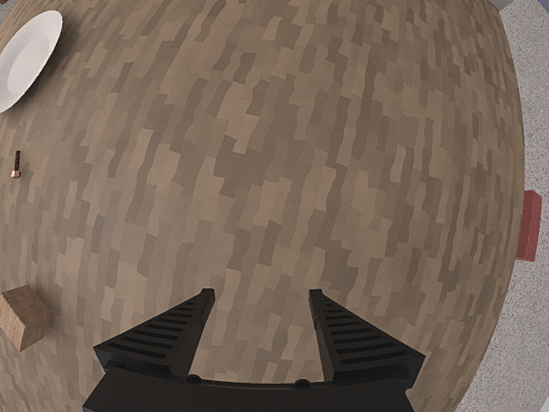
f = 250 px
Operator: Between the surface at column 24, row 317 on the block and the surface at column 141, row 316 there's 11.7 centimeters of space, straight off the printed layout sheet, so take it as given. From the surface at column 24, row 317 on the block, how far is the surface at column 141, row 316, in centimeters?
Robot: 11.7 cm
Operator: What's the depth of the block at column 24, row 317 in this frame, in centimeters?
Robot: 12.3 cm
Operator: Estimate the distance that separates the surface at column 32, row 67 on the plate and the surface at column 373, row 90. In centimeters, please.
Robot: 36.4 cm
